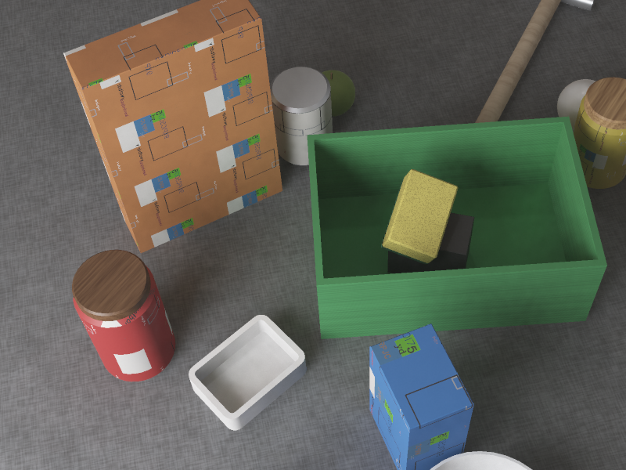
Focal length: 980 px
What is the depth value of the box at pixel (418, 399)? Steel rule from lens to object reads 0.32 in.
Roughly 35.8 in. The 0.32 in figure must have the wrong number or unit.
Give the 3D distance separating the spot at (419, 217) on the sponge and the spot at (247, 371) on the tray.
approx. 10.1 in
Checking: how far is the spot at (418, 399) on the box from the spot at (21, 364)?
approx. 18.7 in
